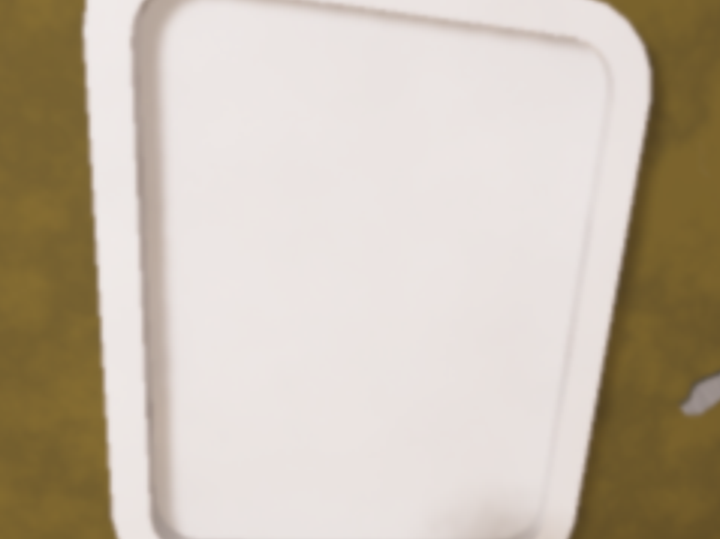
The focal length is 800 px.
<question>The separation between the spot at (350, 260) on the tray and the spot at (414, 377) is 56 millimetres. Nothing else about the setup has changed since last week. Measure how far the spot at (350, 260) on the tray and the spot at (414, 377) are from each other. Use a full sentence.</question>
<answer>The direct distance between the spot at (350, 260) on the tray and the spot at (414, 377) works out to 56 millimetres.</answer>
